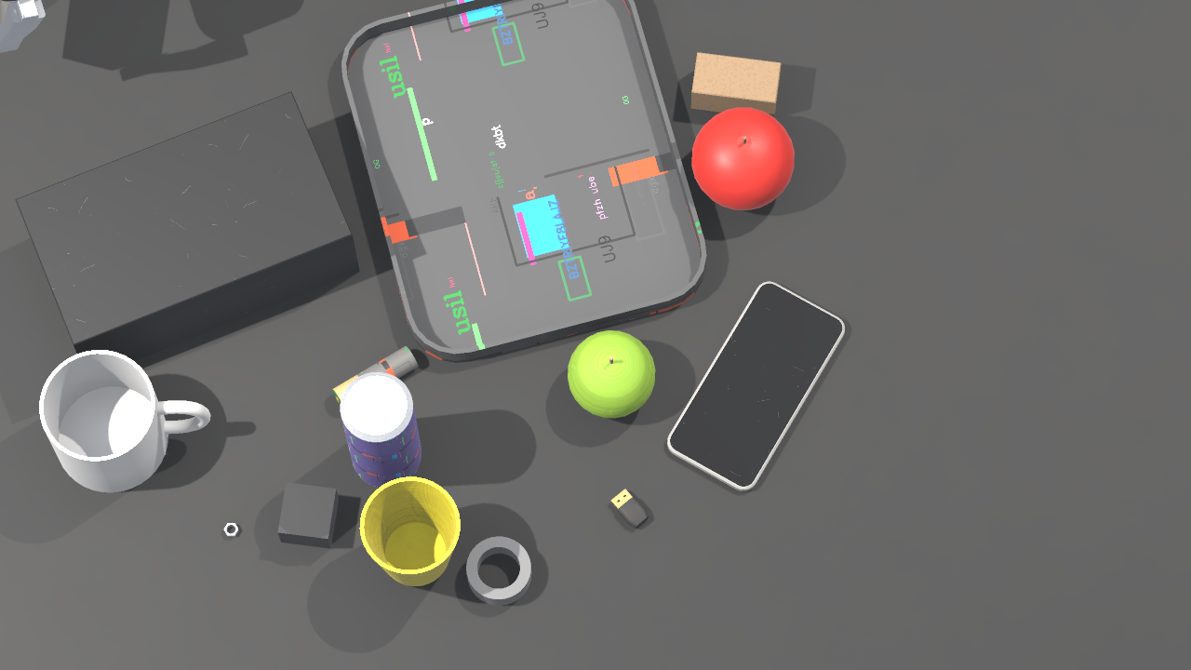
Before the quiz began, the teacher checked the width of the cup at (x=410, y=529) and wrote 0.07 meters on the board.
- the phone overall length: 0.14 meters
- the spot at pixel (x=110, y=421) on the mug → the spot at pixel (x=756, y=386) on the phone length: 0.44 meters
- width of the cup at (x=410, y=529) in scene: 0.07 meters
